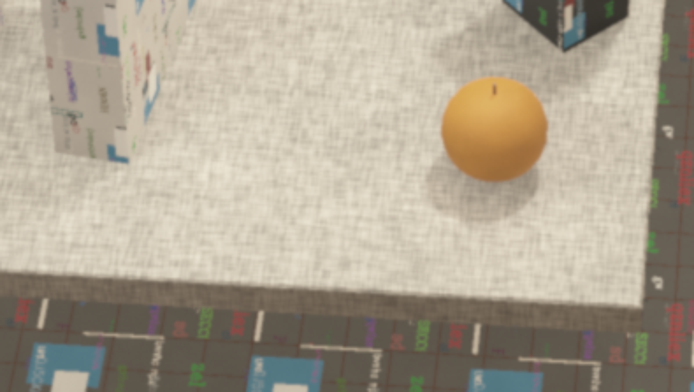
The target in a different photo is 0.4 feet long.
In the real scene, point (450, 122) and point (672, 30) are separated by 4.3 feet, point to point.
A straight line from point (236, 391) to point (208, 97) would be 2.9 feet long.
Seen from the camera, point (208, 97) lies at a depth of 10.6 feet.
